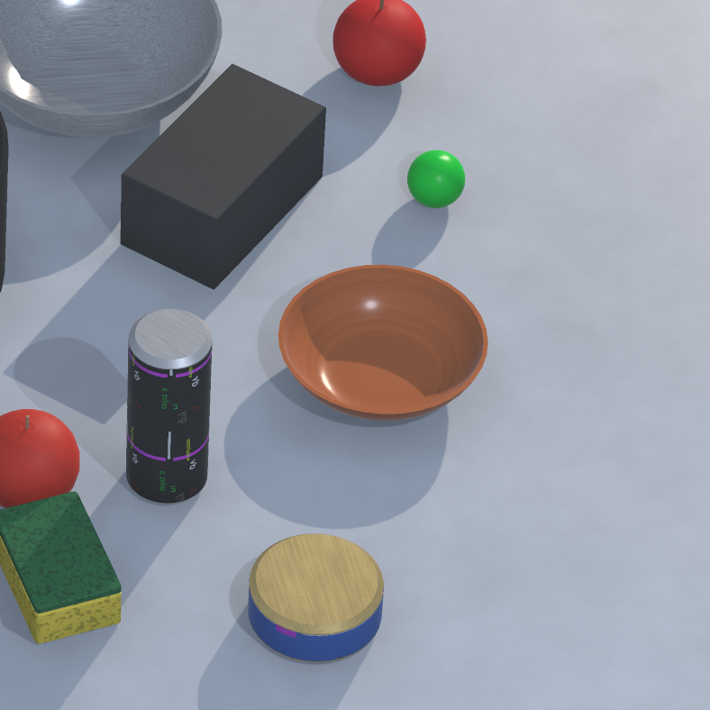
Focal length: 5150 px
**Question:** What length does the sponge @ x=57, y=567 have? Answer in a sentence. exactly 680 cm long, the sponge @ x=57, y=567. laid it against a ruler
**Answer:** It looks closer to 9 cm, so I'd double-check that 680 cm.

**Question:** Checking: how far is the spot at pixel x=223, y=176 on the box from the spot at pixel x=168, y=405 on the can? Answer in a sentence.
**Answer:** It comes to 25 cm.

